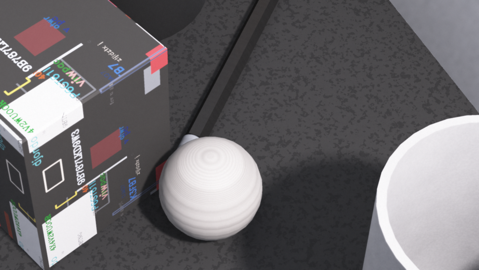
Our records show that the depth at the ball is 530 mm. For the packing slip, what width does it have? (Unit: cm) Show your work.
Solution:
Depth = 53.0 cm (given)
Endpoints: (174, 225), (247, 152)
Size in the image = sqrt((247 - 174)^2 + (225 - 152)^2) = 103 px
Focal length ≈ 1250 px
True size = depth * size in the image / focal length = 53.0 * 103 / 1250 = 4.4 cm
